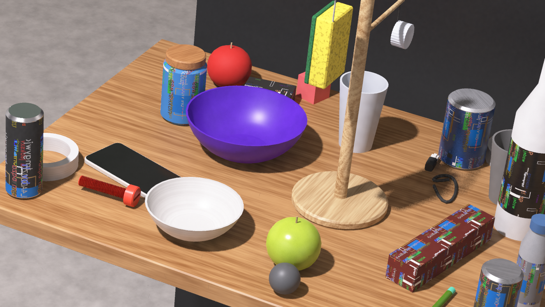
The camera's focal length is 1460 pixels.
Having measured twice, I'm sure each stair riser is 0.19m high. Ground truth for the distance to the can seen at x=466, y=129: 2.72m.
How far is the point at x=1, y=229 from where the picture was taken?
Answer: 4.33m
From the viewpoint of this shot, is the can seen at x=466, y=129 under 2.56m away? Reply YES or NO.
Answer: NO
